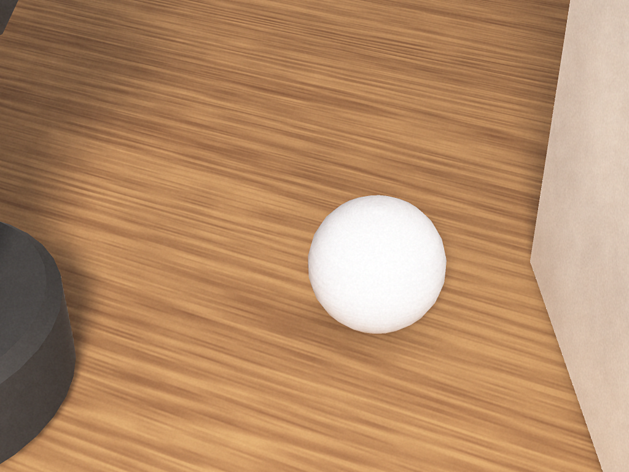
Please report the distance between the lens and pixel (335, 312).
~324 mm
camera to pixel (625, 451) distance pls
~272 mm
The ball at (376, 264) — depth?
~311 mm
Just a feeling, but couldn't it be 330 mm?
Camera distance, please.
~311 mm
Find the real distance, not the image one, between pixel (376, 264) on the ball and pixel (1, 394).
~112 mm
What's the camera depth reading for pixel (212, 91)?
~463 mm
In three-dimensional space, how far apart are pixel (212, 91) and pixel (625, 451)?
~257 mm
